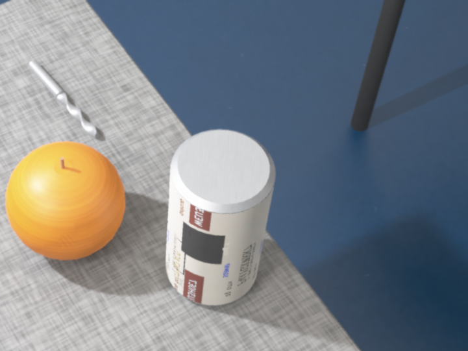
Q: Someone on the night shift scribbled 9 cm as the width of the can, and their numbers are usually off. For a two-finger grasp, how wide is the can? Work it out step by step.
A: Distance from the camera ≈ 66.3 cm
Edge pixels: (168, 215), (267, 220)
Span in pixels = √((267 − 168)² + (220 − 215)²) = 99 px
Focal length ≈ 1030 px
Physical span = distance from the camera × span in pixels / focal length = 66.3 × 99 / 1030 = 6.4 cm
